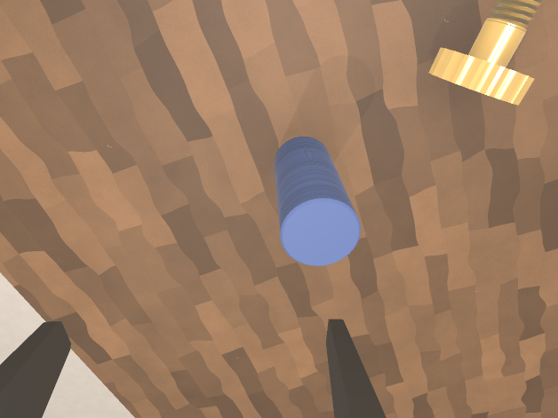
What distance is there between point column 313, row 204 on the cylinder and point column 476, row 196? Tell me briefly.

It's about 6.2 inches.

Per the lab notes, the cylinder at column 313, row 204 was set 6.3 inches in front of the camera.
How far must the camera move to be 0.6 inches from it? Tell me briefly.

It works out to 5.7 inches.

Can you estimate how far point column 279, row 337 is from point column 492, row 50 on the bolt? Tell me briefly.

I get 10 inches.

